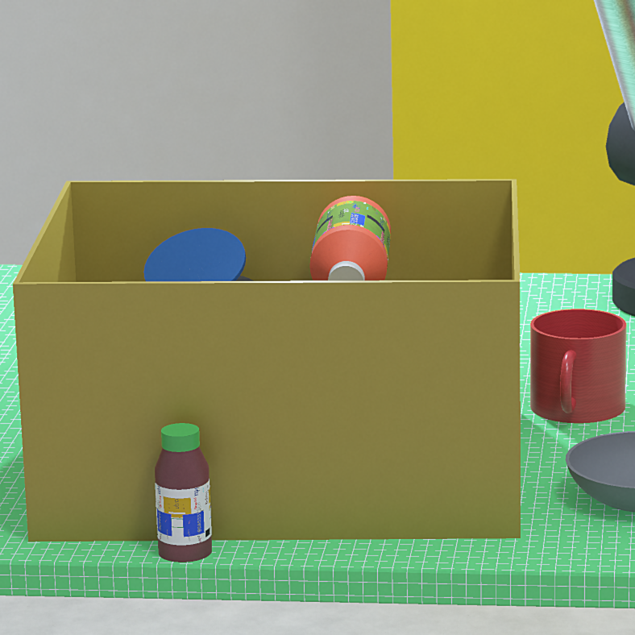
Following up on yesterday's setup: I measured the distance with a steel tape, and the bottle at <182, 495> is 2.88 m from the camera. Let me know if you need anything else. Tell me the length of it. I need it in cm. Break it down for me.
Distance: about 288.0 cm (your figure)
Edges: (179, 423), (185, 561)
Apparent span = sqrt((185 - 179)^2 + (561 - 423)^2) = 138 px
Focal length: about 2820 px
True span = distance * apparent span / focal length = 288.0 * 138 / 2820 = 14.1 cm
